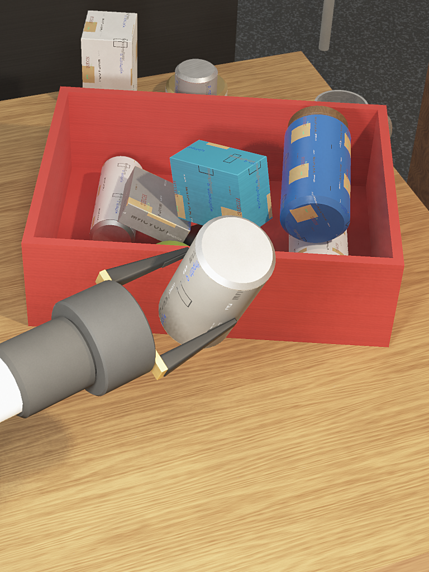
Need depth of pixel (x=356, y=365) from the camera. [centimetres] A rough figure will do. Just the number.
132
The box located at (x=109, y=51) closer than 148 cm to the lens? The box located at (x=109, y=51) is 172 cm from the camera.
nope
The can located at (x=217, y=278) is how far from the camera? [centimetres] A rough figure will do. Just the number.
102
